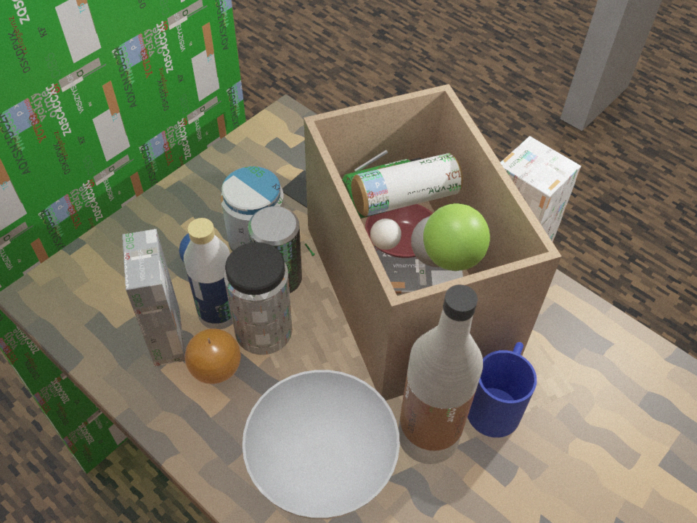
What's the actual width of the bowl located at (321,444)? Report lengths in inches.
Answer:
6.9
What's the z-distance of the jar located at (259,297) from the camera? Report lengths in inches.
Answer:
35.5
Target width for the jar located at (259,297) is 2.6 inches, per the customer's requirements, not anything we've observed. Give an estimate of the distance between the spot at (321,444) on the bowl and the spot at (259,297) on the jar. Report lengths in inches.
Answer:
7.7
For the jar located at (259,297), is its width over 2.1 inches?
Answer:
Yes.
